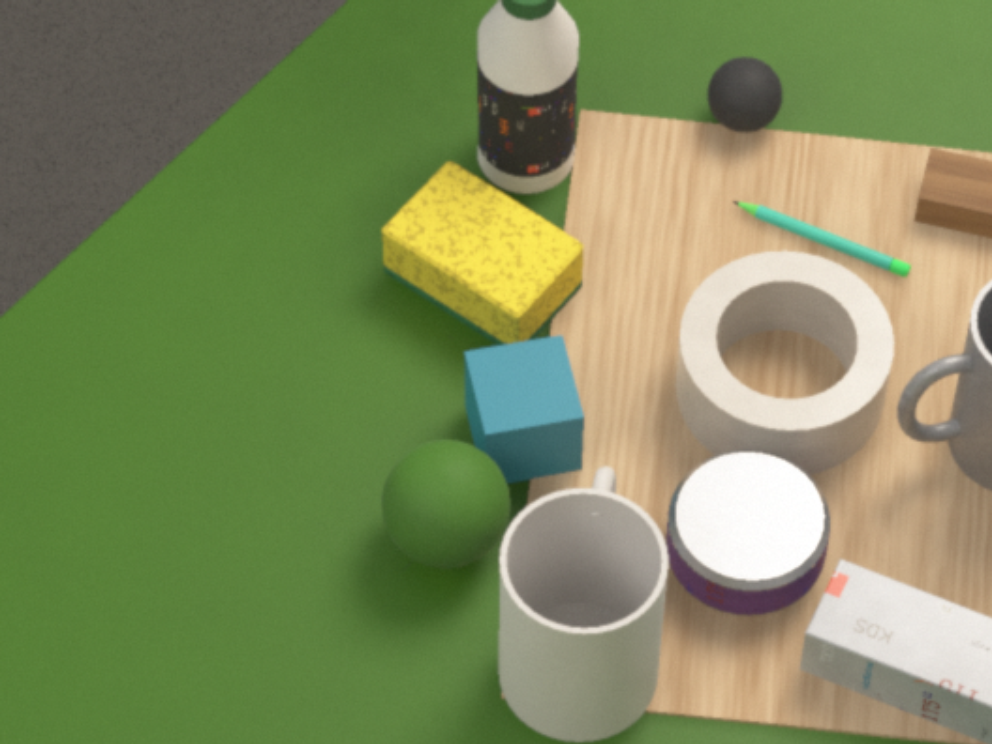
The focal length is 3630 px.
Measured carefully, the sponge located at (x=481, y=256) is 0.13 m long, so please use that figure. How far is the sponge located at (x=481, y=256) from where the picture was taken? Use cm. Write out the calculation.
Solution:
Real size: about 13.0 cm (as stated)
Edge pixels: (404, 207), (560, 307)
Size in pixels = sqrt((560 - 404)^2 + (307 - 207)^2) = 185 px
Distance from the camera = focal length * real size / size in pixels = 3630 * 13.0 / 185 = 255.1 cm
